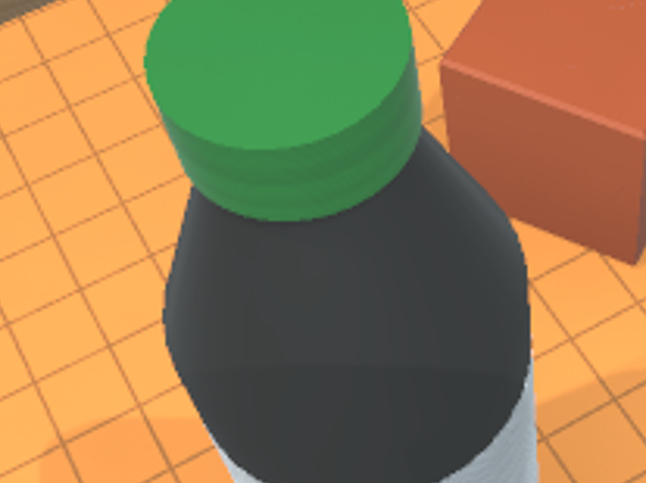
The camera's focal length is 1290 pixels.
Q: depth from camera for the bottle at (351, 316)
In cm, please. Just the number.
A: 16.3
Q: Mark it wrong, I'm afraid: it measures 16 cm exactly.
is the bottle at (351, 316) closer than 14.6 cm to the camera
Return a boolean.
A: false
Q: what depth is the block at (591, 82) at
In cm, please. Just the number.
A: 28.4
